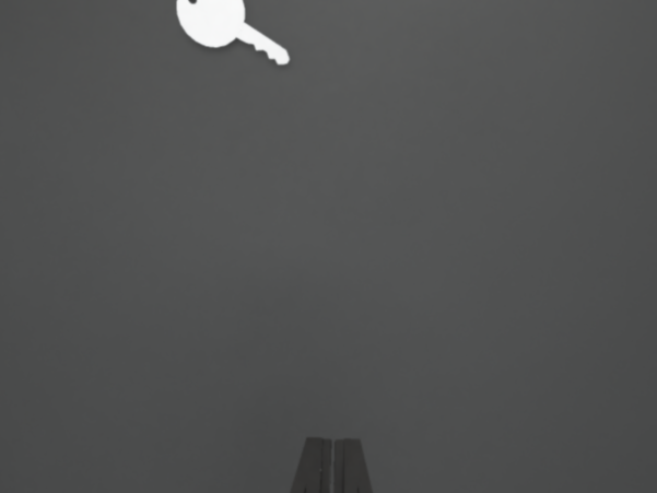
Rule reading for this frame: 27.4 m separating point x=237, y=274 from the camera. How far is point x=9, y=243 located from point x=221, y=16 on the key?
~16.4 centimeters
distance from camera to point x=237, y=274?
I think there's been a mix-up: it looks like 27.4 centimeters, not 27.4 m.
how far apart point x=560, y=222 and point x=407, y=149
~8.3 centimeters
